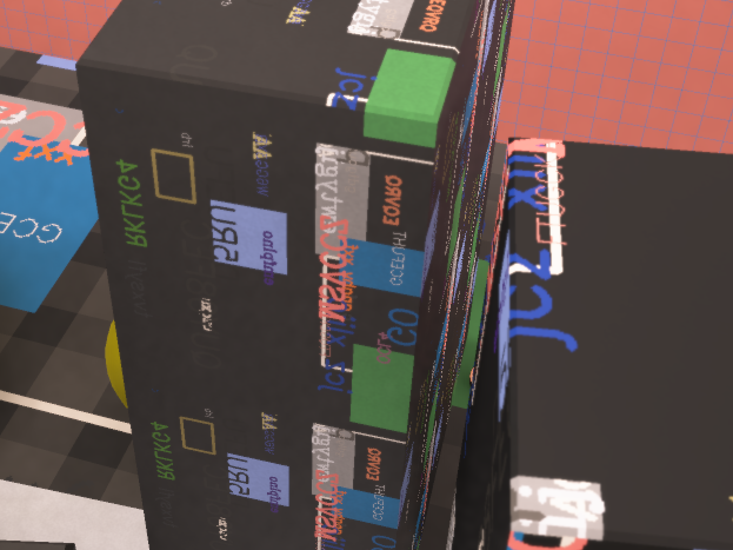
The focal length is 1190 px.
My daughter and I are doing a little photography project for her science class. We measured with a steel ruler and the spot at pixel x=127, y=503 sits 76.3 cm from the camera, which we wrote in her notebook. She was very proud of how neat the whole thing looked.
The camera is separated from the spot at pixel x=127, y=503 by 76.3 cm.
